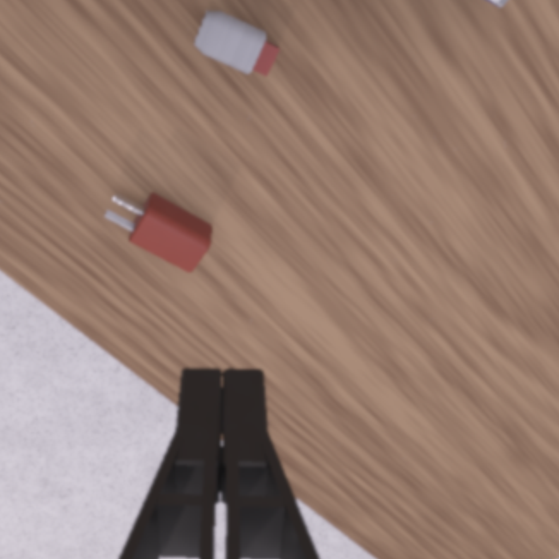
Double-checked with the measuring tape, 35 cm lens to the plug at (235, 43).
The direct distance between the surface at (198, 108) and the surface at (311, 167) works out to 8.5 cm.
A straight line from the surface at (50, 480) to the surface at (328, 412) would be 133.9 cm long.
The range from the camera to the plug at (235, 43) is 35 cm.
